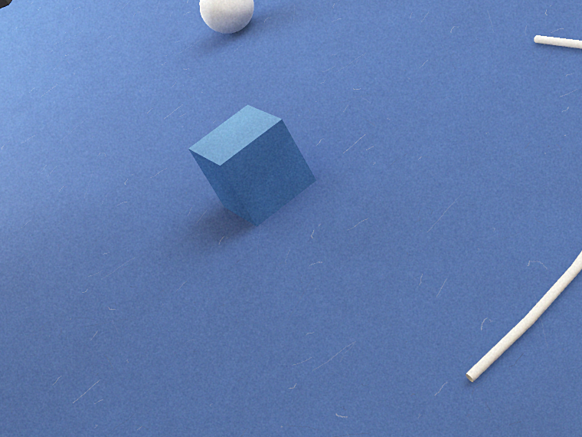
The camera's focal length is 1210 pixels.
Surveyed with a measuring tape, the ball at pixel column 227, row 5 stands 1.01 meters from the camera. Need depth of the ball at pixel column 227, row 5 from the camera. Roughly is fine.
1.01 meters
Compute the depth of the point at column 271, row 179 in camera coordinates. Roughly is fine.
0.75 meters
